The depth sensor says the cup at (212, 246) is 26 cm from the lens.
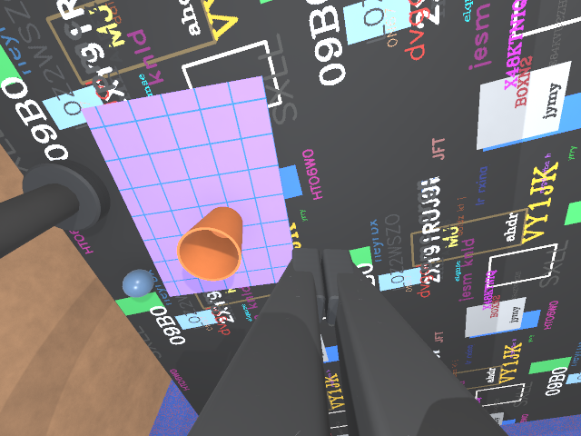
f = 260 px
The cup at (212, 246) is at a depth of 26 cm.
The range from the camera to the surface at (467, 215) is 27 cm.
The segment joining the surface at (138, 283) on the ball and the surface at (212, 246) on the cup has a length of 9 cm.
